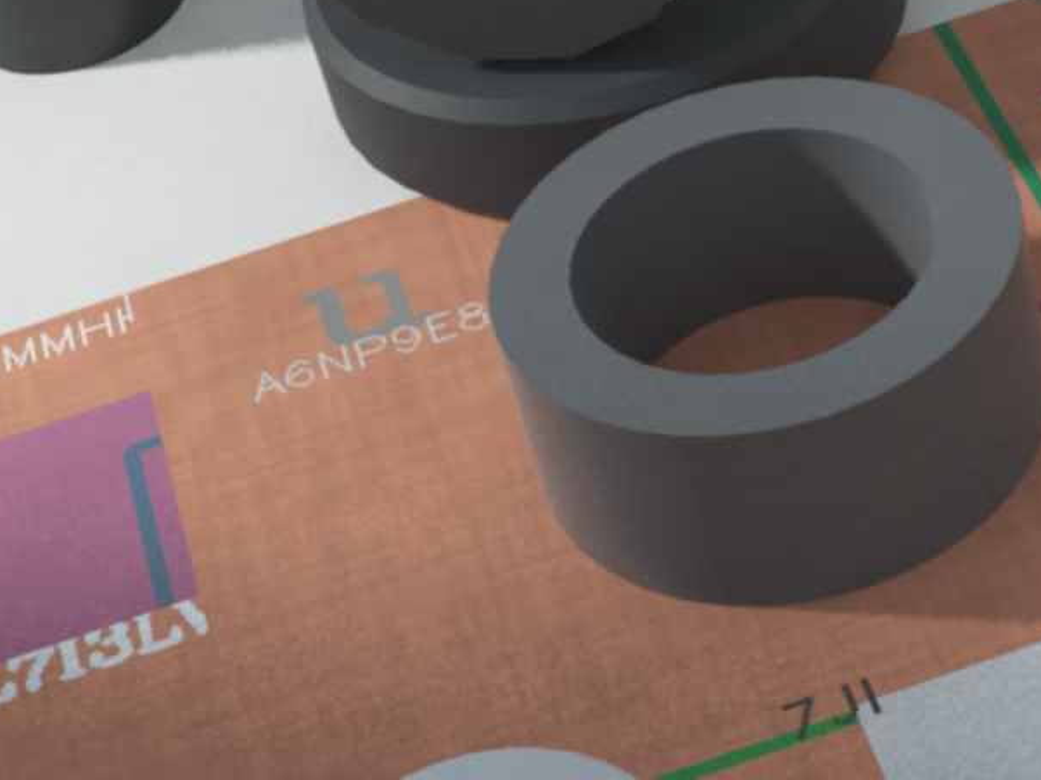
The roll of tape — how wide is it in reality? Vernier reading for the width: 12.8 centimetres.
12.8 centimetres
